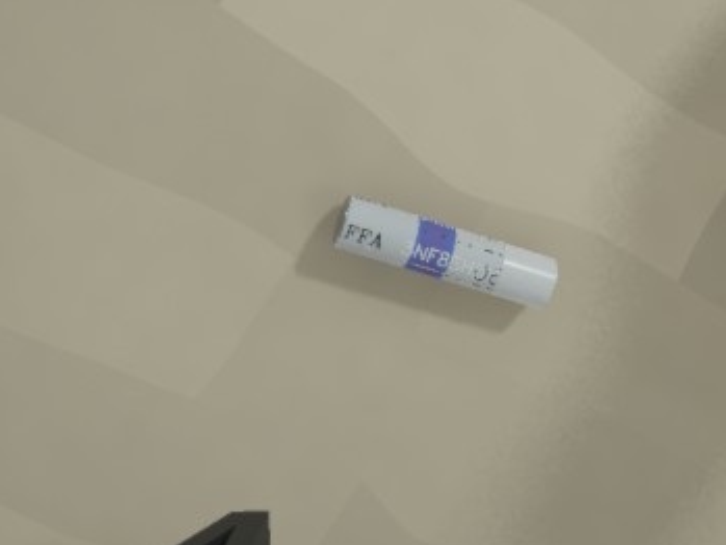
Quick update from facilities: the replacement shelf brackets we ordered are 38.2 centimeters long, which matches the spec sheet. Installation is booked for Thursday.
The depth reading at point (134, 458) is 21.2 centimeters.
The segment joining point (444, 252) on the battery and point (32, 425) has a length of 8.7 centimeters.
